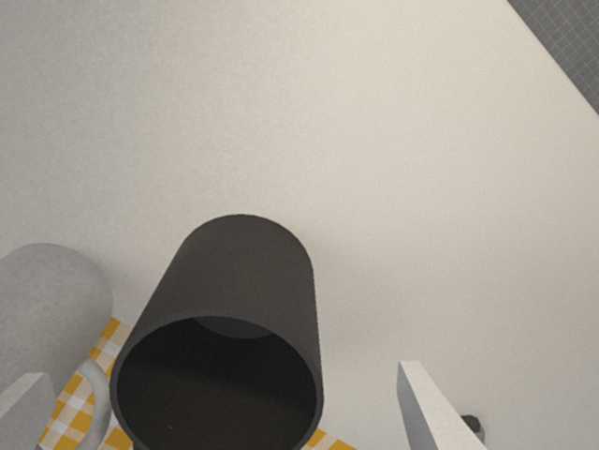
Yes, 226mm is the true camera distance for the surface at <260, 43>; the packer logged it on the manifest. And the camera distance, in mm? 226mm.
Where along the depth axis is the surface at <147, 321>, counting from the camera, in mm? 173mm.
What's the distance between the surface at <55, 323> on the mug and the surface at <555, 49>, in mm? 941mm.
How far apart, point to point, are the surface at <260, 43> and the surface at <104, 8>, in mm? 78mm.
